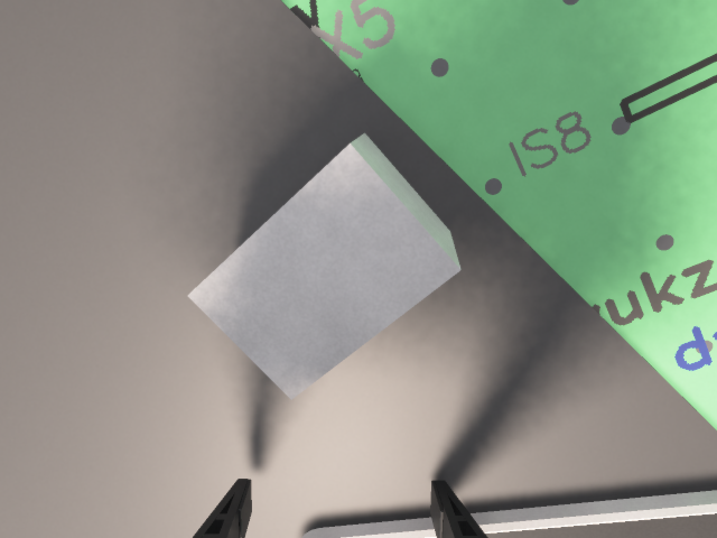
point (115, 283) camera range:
6 inches.
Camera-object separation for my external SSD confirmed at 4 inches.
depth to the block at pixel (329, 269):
4 inches.
